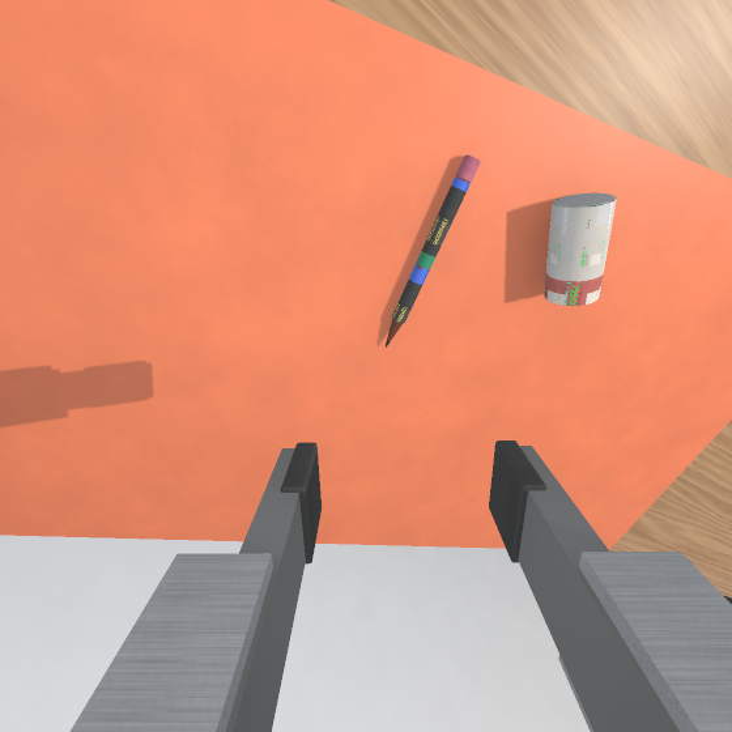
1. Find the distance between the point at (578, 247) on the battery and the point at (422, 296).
9.5 centimeters
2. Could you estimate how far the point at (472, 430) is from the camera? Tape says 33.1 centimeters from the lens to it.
33.1 centimeters
